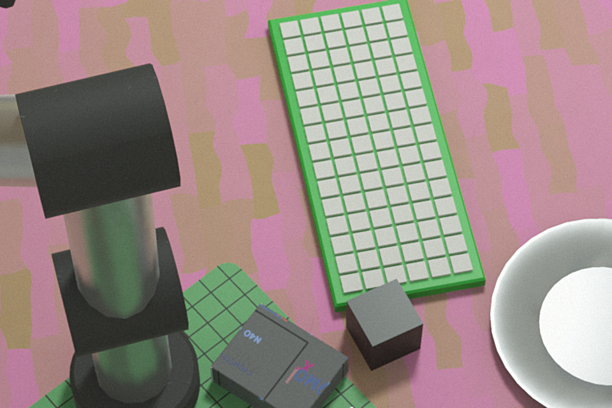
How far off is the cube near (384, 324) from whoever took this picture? About 1.61 metres.
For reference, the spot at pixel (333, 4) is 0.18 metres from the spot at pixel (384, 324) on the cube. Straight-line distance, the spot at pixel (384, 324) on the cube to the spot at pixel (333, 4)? 0.18 metres.
